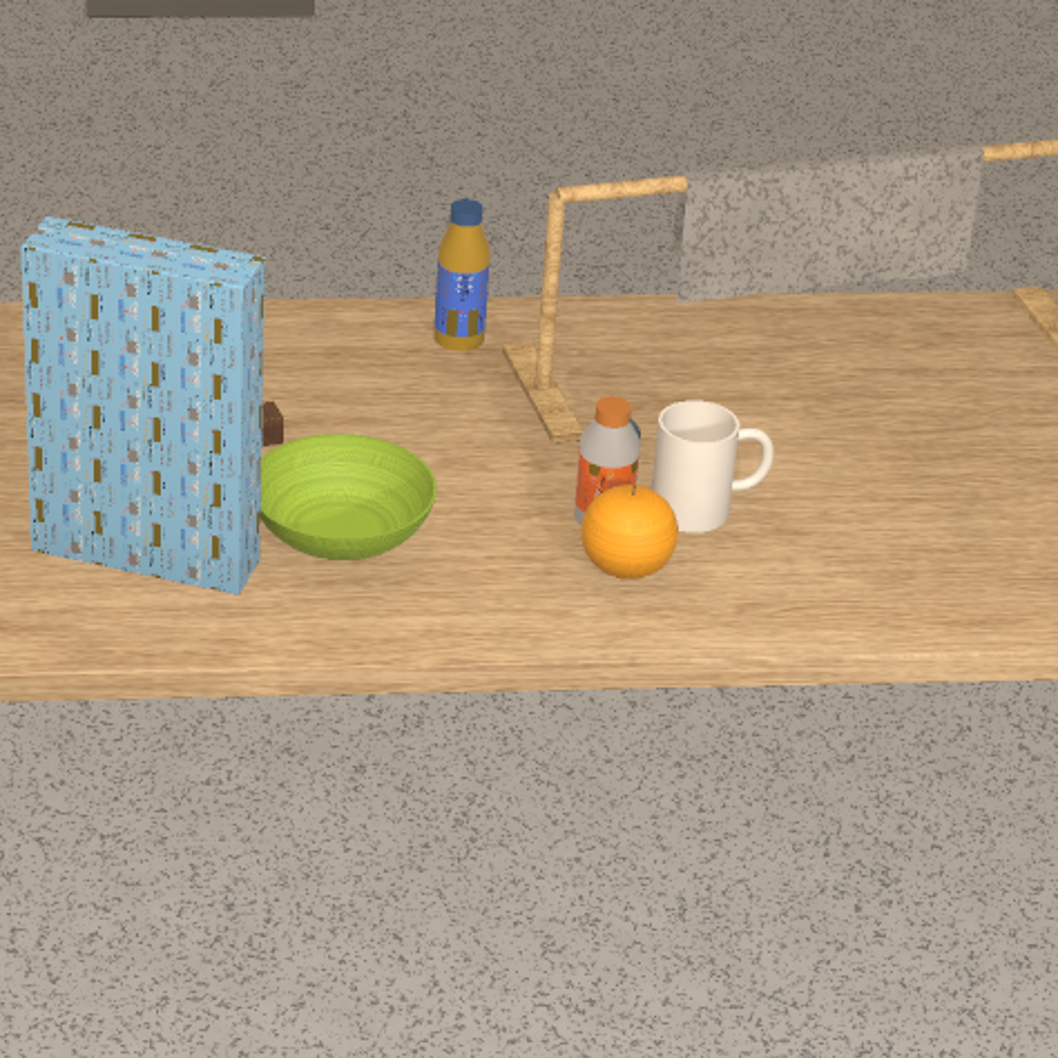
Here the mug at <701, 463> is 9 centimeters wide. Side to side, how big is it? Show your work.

Physical span ≈ 9.0 cm (given)
Answer: 9.0 cm
